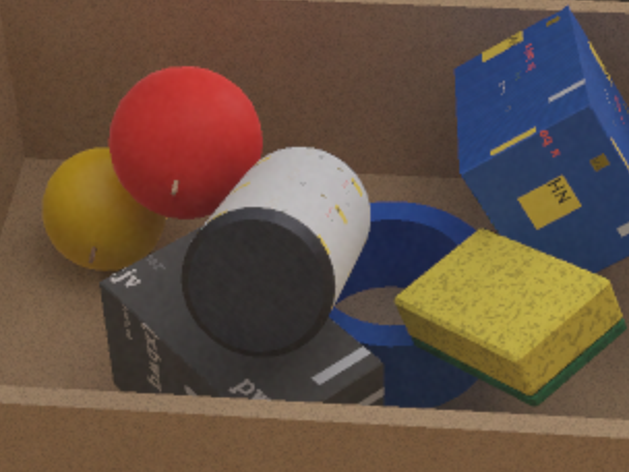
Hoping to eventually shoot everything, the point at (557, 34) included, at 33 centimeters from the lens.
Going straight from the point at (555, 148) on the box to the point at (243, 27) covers 21 centimeters.
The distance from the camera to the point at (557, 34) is 92 centimeters.
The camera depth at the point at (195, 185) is 89 centimeters.
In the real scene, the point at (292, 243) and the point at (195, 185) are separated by 15 centimeters, point to point.
